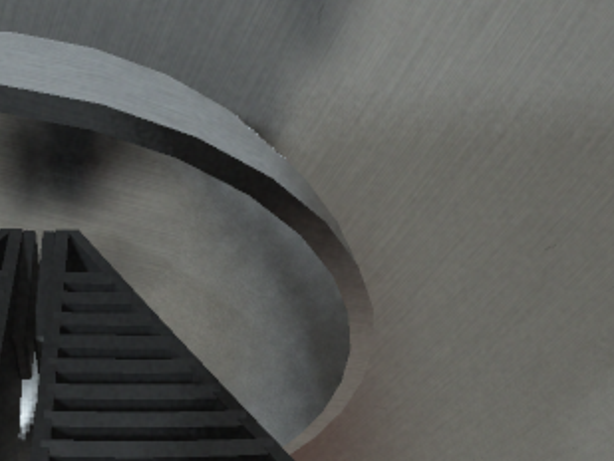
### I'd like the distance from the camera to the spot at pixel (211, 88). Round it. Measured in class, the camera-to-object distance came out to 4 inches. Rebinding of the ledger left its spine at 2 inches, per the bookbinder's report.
4 inches, going by the figure you gave.

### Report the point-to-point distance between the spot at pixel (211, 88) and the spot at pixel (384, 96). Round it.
1 inch

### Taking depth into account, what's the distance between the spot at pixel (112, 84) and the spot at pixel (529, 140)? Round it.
I get 3 inches.

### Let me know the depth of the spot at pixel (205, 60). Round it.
Depth: 4 inches.

